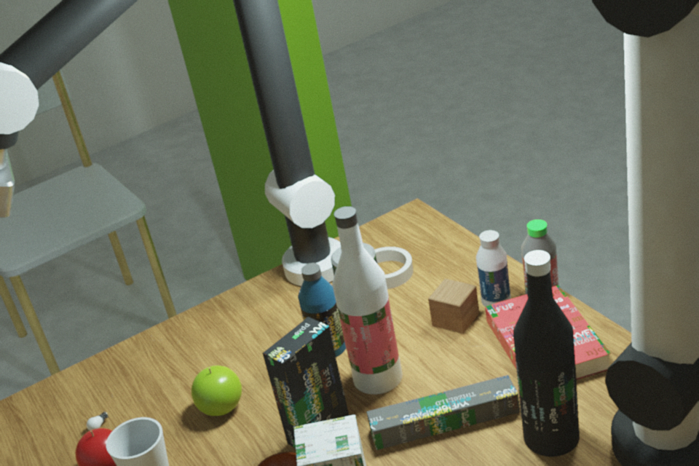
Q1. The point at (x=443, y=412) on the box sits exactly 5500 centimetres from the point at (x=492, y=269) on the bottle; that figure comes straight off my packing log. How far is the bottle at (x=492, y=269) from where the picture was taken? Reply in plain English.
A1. Estimated at 158 centimetres.

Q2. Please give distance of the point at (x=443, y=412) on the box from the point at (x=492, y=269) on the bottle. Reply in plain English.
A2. 5500 centimetres can't be right. It looks like about 28 centimetres.

